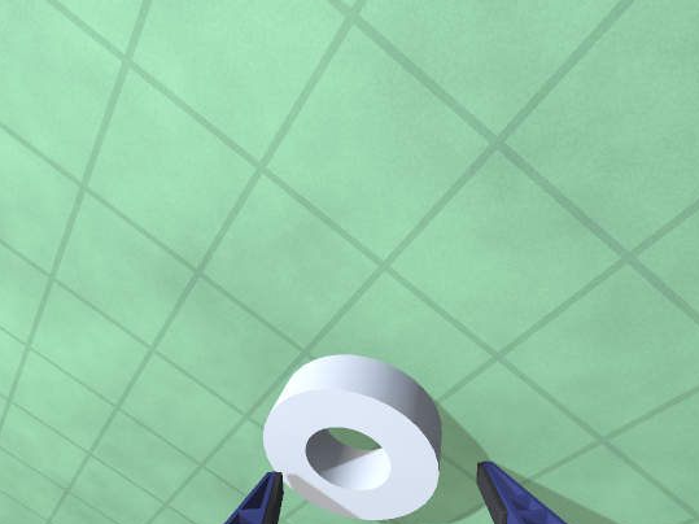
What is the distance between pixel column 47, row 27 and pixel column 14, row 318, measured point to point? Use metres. Somewhere around 0.128 m.
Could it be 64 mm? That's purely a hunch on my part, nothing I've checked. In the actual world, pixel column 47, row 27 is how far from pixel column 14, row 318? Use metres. Straight line: 0.128 m.
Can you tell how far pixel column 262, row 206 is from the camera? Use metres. Depth: 0.136 m.
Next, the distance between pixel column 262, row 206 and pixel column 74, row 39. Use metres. It's about 0.073 m.
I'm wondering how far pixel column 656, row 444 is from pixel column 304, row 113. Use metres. Around 0.157 m.
